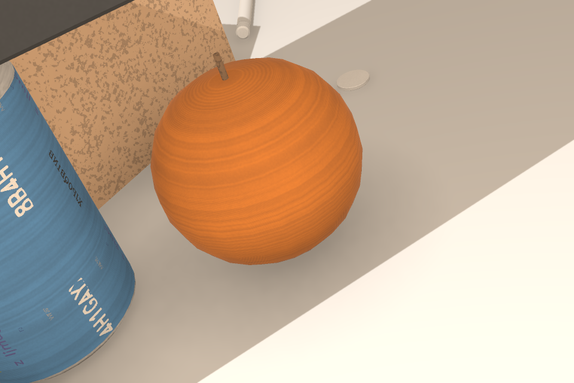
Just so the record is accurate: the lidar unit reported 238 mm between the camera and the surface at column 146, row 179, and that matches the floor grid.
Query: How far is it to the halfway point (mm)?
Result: 119 mm
